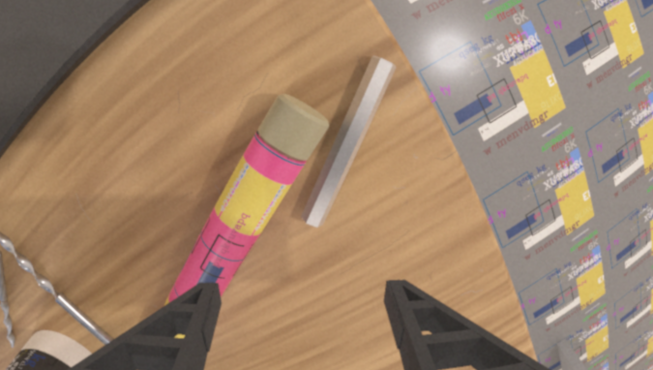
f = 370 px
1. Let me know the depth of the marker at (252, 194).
roughly 10.2 cm
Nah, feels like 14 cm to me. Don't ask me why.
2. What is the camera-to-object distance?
roughly 10.2 cm
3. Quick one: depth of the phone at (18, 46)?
roughly 9 cm
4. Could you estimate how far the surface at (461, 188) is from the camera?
roughly 12.2 cm
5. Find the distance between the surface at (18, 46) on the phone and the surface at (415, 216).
roughly 15 cm
